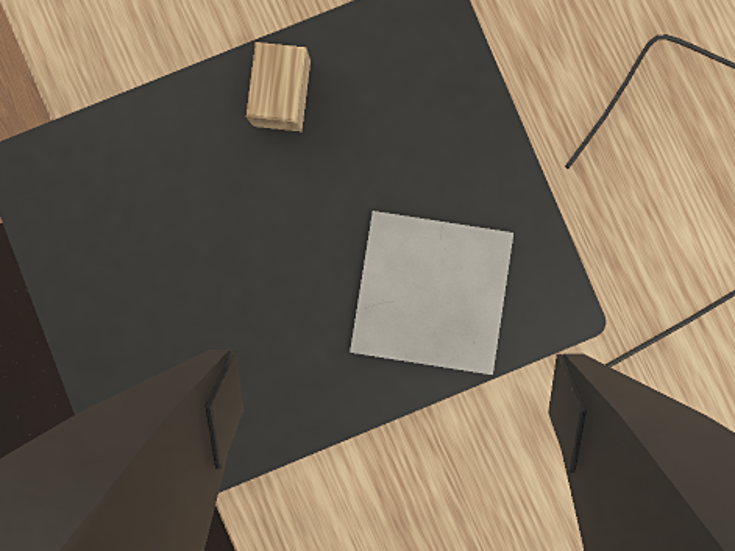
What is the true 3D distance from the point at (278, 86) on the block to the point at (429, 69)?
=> 9.9 centimeters.
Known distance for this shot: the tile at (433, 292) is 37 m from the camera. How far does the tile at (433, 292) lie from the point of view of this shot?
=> About 37.4 centimeters, going by the photo. Is 37 m a typo?
